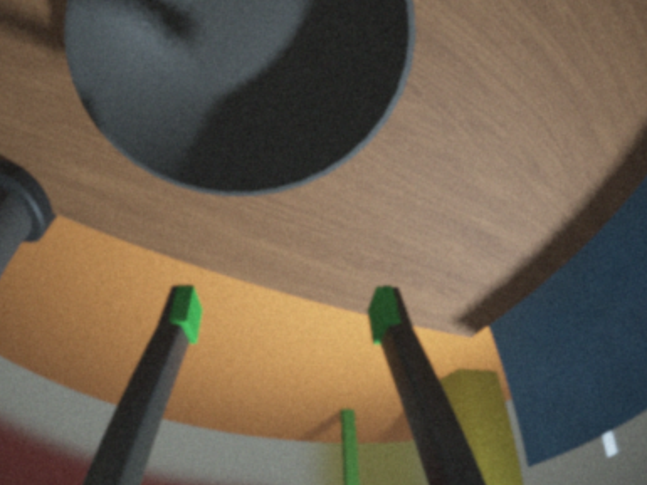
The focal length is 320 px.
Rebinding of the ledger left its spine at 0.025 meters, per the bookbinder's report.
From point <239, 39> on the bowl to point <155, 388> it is 0.172 meters.
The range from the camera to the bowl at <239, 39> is 0.148 meters.
